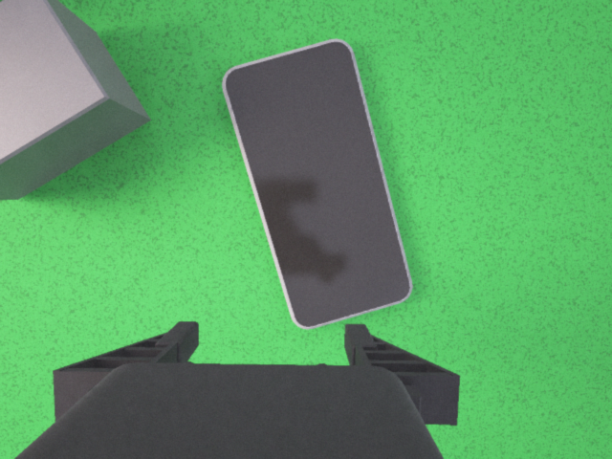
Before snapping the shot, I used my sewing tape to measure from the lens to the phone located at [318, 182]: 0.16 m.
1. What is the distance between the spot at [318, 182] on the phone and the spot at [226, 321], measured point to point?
0.084 m
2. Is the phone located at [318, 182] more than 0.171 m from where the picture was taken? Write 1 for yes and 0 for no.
0
